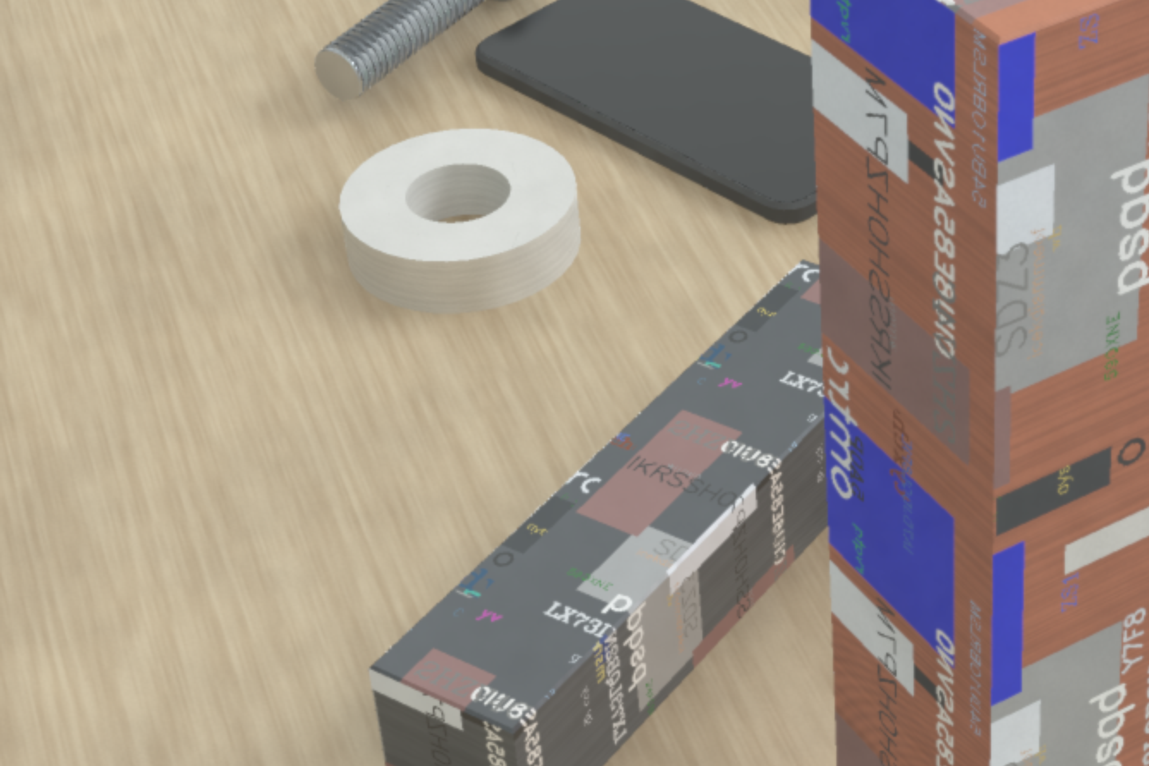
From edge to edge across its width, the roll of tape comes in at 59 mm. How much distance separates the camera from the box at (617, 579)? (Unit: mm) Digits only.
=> 572
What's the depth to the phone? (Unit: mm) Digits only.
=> 768
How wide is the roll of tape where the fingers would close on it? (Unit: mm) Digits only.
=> 59
